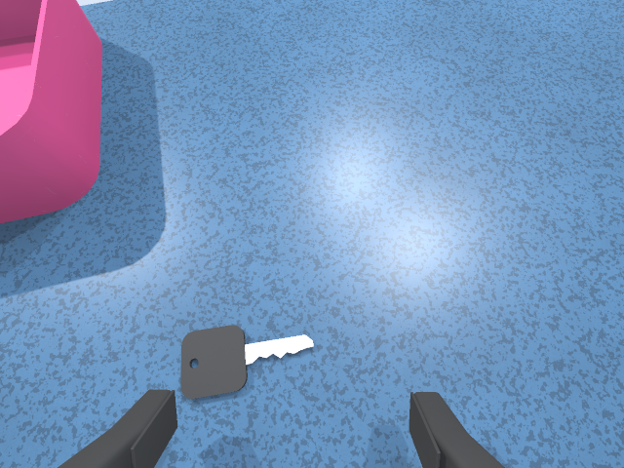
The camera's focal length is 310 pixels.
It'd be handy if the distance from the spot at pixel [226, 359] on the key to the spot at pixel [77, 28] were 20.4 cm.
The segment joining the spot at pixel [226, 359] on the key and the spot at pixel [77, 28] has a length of 22.8 cm.
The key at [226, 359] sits 13.8 cm from the camera.
